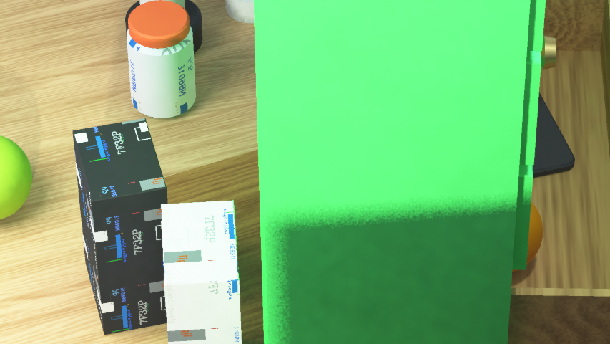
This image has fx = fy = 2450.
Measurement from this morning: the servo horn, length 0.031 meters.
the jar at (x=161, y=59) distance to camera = 2.3 meters
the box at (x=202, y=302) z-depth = 1.97 meters
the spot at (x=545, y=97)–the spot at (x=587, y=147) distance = 0.07 meters
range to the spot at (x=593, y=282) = 2.02 meters
